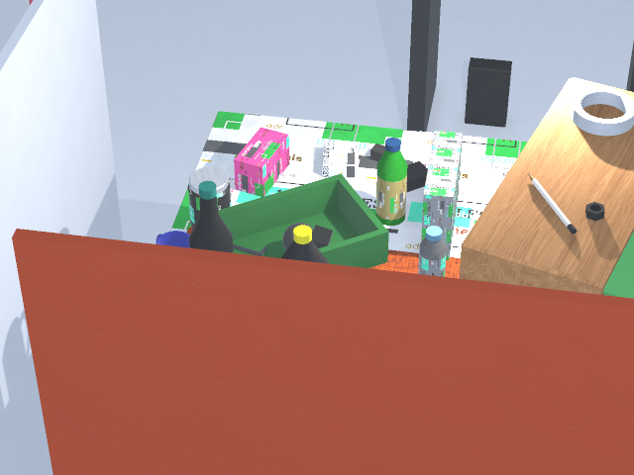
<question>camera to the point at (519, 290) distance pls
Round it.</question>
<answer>6 feet</answer>
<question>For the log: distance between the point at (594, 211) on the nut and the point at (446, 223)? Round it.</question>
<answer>2 feet</answer>
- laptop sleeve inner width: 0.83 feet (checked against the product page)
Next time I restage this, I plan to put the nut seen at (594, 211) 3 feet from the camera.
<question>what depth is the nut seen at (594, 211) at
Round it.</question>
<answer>7 feet</answer>
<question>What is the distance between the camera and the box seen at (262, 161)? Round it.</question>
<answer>10 feet</answer>
